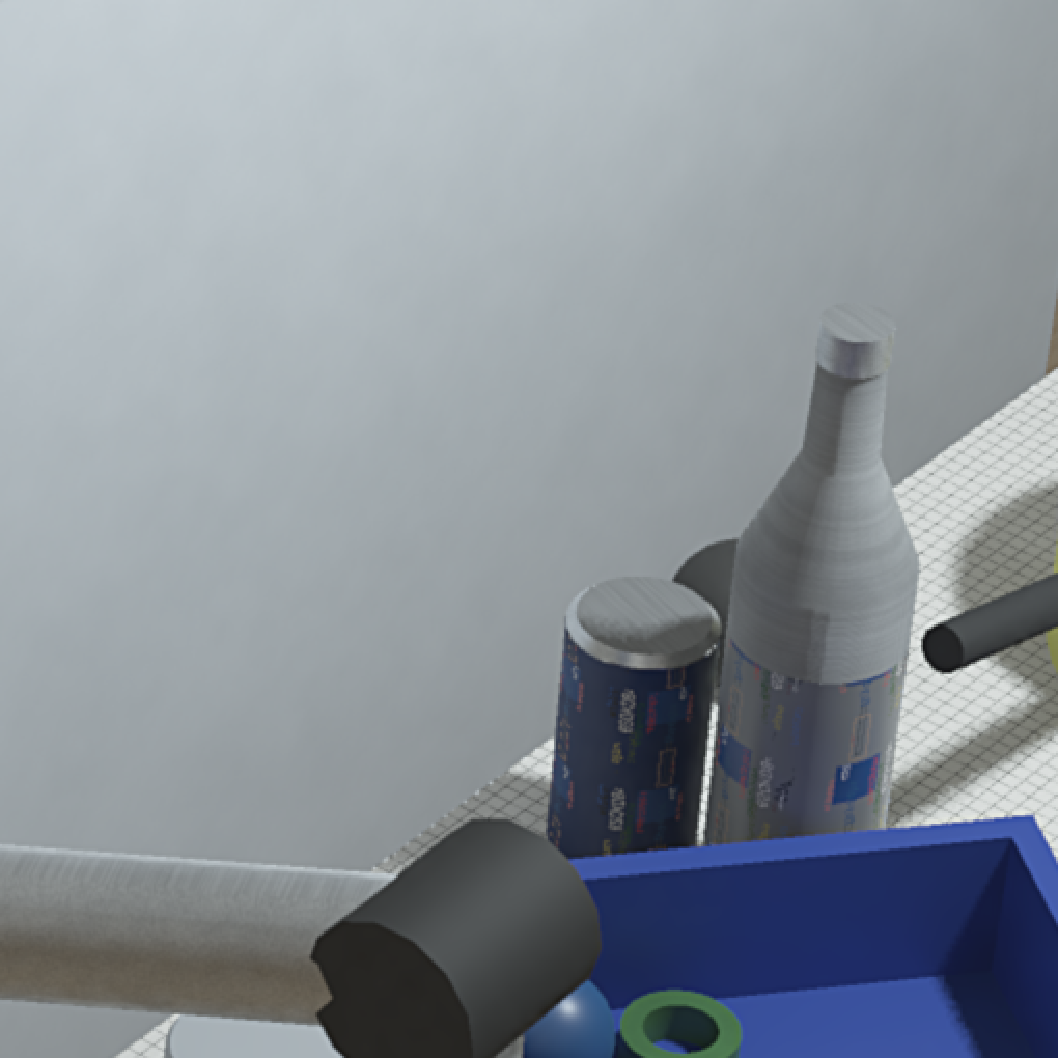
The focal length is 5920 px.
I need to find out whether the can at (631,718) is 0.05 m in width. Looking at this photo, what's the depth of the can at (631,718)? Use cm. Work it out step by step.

Actual span ≈ 6.4 cm
Edge pixels: (556, 712), (707, 726)
Apparent span = √((707 − 556)² + (726 − 712)²) = 152 px
Depth = focal length × actual span / apparent span = 5920 × 6.4 / 152 = 249.3 cm
